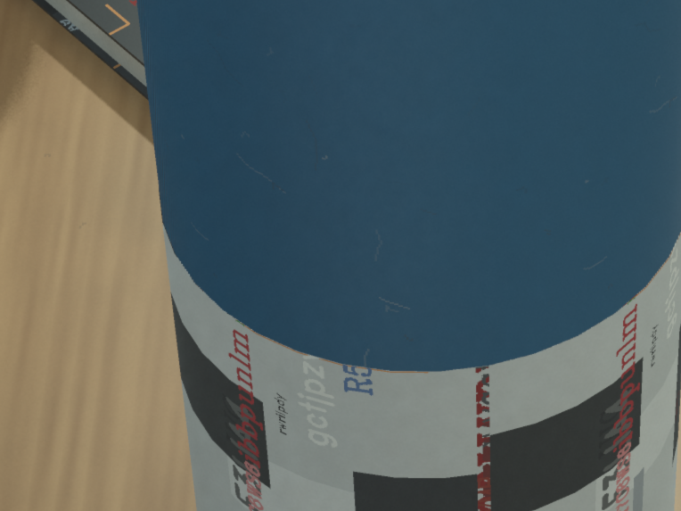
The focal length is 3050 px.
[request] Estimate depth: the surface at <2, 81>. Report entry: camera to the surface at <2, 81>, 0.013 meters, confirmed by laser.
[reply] I think there's been a mix-up: it looks like 0.756 meters, not 0.013 meters.
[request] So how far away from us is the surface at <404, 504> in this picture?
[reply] ~0.497 meters
